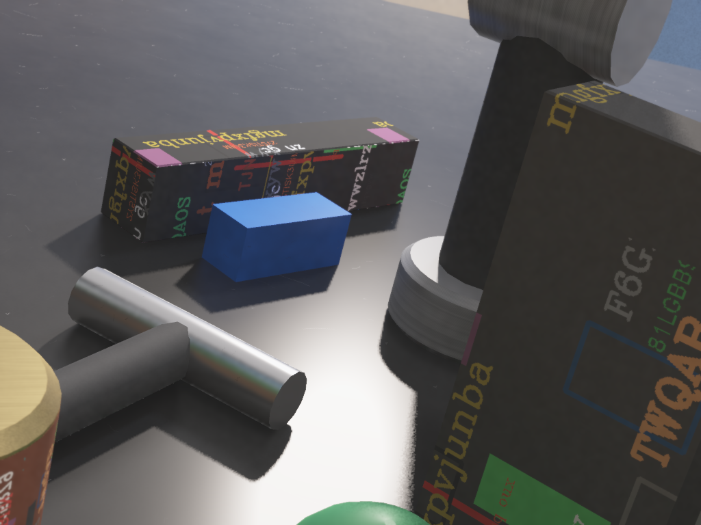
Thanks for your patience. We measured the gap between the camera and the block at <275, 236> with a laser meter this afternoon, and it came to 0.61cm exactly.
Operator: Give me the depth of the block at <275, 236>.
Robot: About 66cm, going by the photo. Is 0.61cm a typo?
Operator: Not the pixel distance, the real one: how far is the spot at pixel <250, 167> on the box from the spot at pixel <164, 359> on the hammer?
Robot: 20cm.
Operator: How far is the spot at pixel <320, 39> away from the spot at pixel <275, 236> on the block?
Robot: 52cm.
